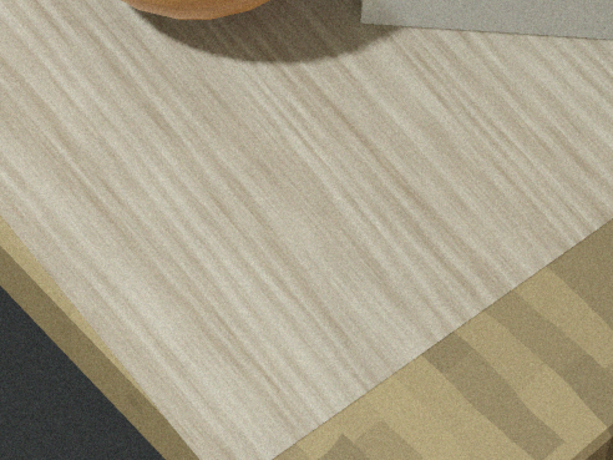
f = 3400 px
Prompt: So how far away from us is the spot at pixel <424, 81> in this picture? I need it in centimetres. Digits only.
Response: 87.7

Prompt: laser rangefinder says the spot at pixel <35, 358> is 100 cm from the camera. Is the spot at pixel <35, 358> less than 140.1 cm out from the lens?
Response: Yes.

